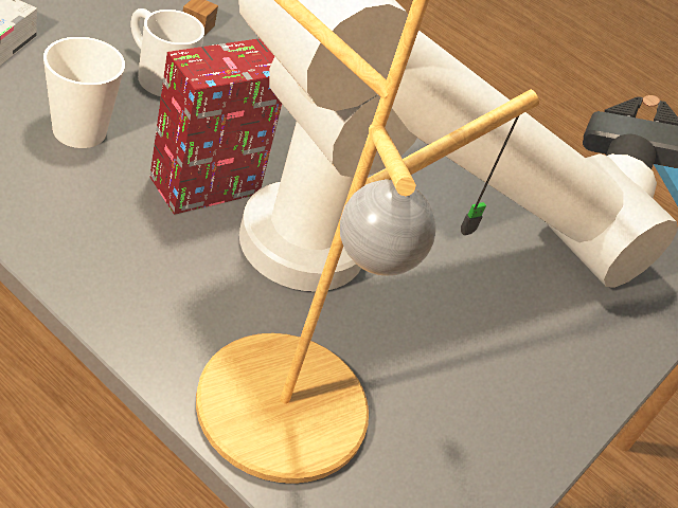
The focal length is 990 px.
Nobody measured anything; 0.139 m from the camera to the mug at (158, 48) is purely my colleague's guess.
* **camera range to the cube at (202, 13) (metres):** 1.23
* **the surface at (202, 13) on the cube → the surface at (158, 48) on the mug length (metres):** 0.148
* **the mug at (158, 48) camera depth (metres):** 1.104
